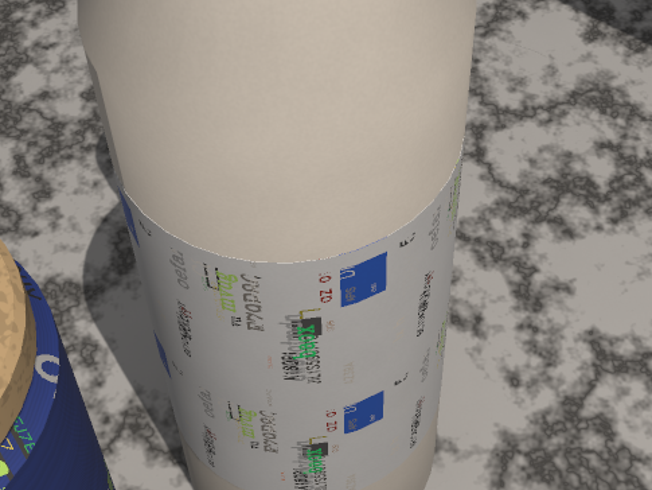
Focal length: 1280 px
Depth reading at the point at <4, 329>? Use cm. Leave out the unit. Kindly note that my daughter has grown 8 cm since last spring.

26.2

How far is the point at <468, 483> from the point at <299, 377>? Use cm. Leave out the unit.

11.7

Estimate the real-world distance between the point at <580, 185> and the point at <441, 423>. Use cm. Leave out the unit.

10.7

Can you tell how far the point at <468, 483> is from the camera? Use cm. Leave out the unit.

38.5

